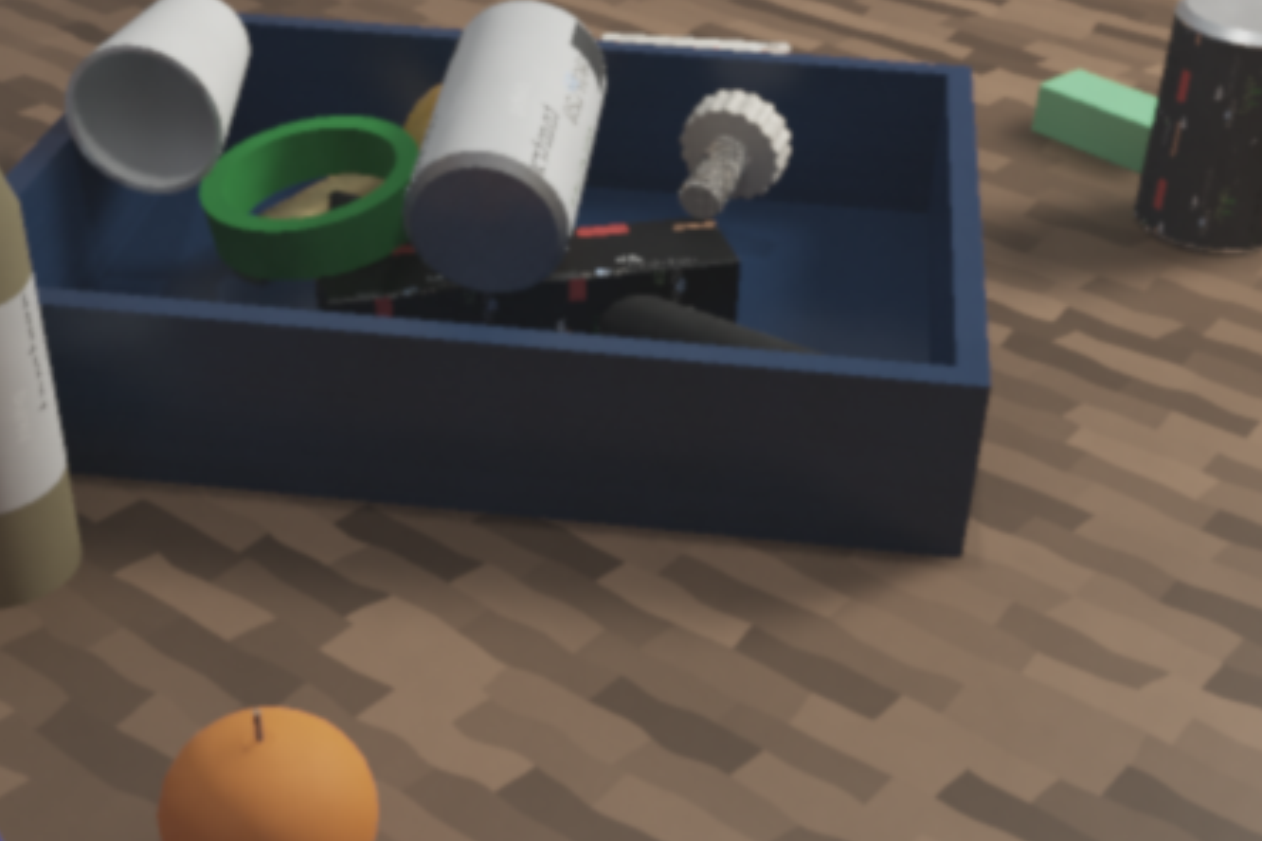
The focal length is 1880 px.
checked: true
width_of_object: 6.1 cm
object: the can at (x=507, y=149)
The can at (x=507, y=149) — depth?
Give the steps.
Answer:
True span = 6.1 cm (your figure)
Edge pixels: (431, 127), (583, 165)
Span in the image = √((583 - 431)² + (165 - 127)²) = 157 px
Distance from the camera = focal length · true span / span in the image = 1880 · 6.1 / 157 = 73.0 cm
